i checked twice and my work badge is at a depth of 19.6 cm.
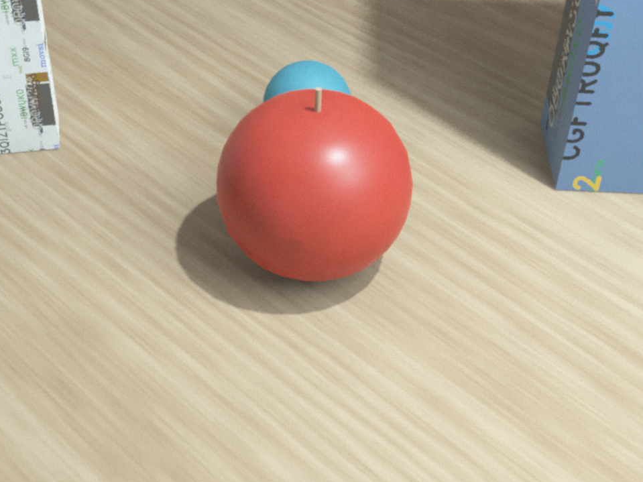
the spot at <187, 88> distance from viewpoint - 55.9 cm
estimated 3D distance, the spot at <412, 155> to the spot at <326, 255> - 12.4 cm
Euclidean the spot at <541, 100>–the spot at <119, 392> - 27.9 cm
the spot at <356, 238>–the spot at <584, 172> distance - 14.1 cm
